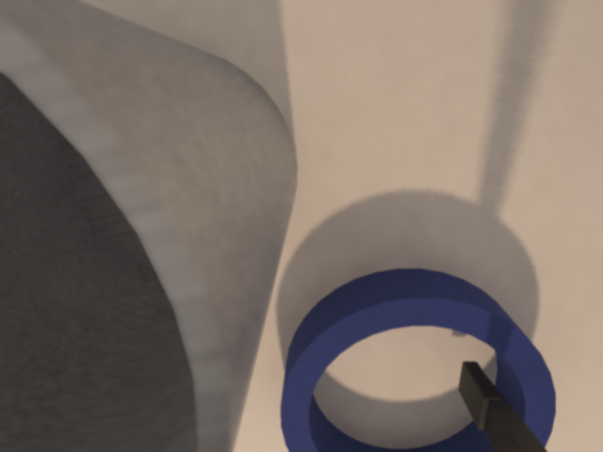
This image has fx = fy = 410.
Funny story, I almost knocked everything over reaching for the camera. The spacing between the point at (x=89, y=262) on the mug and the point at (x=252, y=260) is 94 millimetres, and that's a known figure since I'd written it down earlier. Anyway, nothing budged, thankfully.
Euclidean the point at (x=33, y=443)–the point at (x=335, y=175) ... 94 millimetres
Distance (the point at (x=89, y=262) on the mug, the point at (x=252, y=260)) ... 94 millimetres
